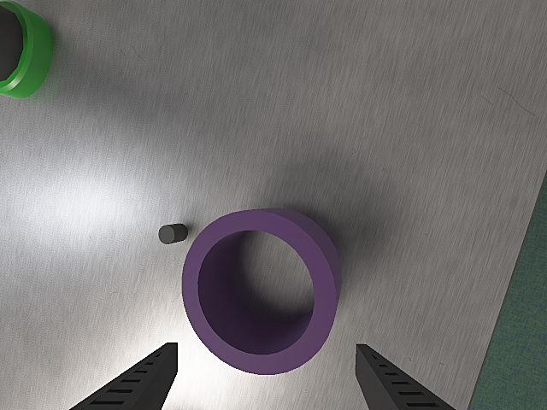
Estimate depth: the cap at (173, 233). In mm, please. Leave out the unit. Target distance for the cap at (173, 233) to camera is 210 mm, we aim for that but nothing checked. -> 224
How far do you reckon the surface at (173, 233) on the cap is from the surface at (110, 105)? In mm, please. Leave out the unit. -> 141
